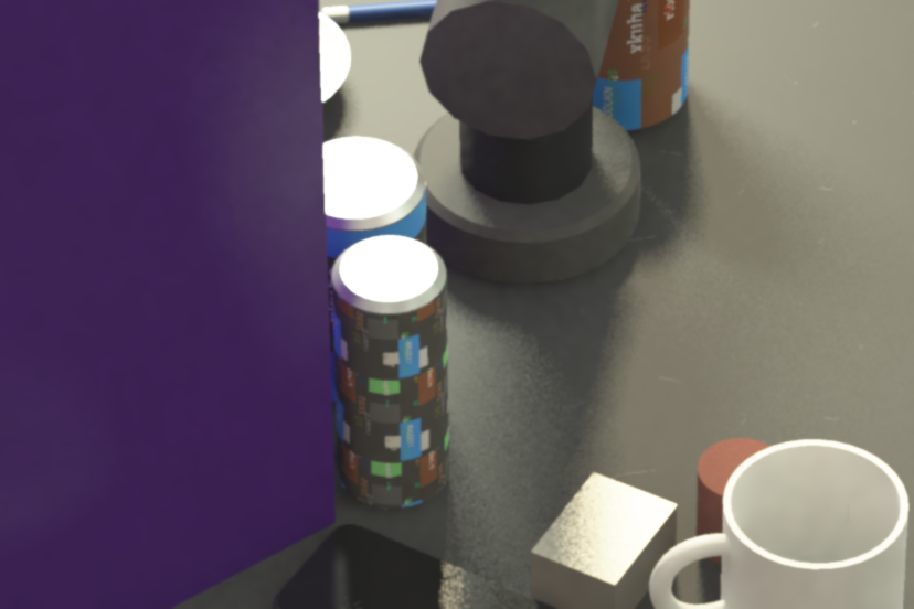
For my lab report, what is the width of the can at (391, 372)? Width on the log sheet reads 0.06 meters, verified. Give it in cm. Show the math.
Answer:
True size = 6.0 cm, as given
No estimate is needed, so the answer is 6.0 cm.
